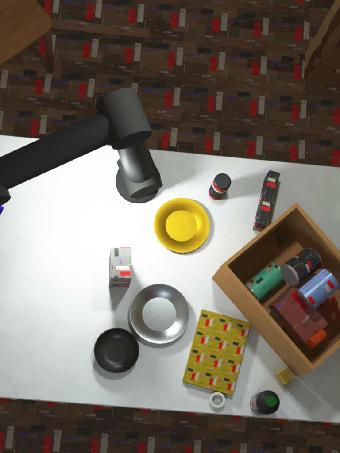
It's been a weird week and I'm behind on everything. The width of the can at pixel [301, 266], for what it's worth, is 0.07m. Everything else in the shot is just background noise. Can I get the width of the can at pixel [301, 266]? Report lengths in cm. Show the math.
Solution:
True size = 7.0 cm (as stated)
So the width is 7.0 cm.
